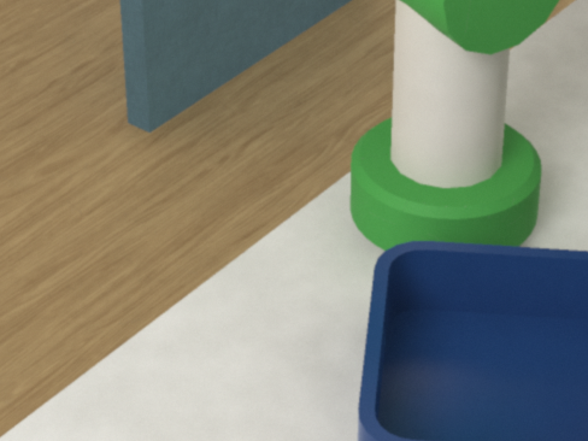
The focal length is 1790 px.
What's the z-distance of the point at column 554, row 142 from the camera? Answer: ~93.1 cm
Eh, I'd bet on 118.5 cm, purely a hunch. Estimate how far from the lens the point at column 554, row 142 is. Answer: ~93.1 cm
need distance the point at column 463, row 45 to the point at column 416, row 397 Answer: ~15.2 cm
